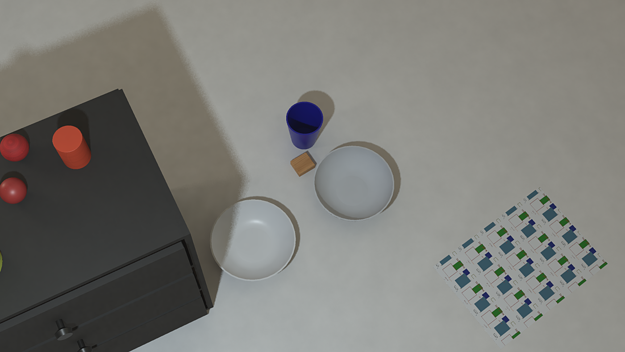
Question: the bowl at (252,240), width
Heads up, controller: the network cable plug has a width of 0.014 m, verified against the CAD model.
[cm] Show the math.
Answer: Distance from the camera ≈ 176.7 cm
Endpoints: (214, 259), (290, 221)
Apparent span = √((290 − 214)² + (259 − 221)²) = 85 px
Focal length ≈ 870 px
True span = distance from the camera × apparent span ÷ focal length = 176.7 × 85 ÷ 870 = 17.3 cm
